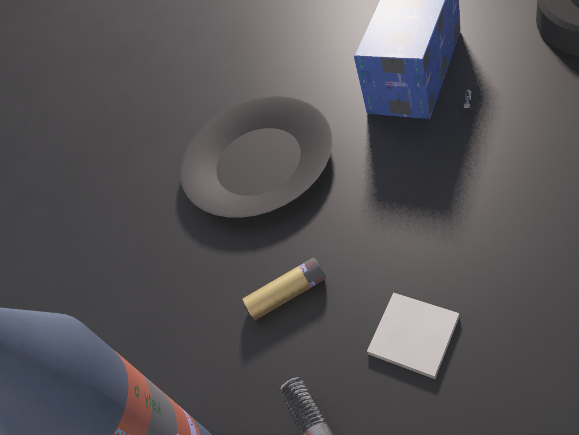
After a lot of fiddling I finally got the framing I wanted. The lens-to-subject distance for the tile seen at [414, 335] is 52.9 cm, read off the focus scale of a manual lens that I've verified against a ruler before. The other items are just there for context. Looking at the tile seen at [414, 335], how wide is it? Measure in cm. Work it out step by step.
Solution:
Distance = 52.9 cm (from the question)
Opposite edges: (380, 321), (447, 346)
Size in the image = √((447 - 380)² + (346 - 321)²) = 72 px
Focal length ≈ 610 px
True size = distance × size in the image / focal length = 52.9 × 72 / 610 = 6.2 cm
